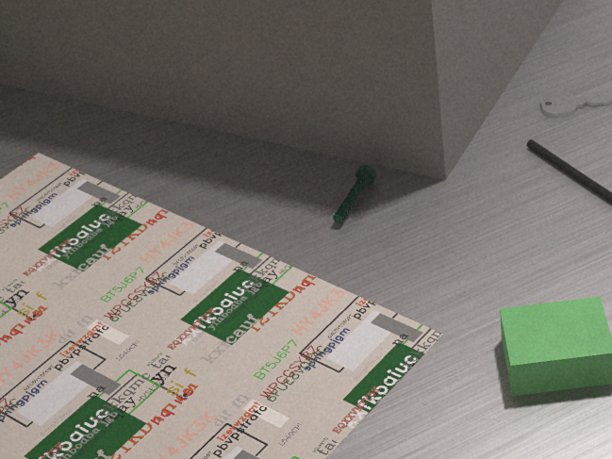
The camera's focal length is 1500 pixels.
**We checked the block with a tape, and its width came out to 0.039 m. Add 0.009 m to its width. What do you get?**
That would be 0.048 m.

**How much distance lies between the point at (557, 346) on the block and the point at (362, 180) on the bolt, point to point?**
Straight line: 0.139 m.

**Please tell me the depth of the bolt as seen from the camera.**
0.644 m from the camera.

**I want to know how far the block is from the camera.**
0.545 m.

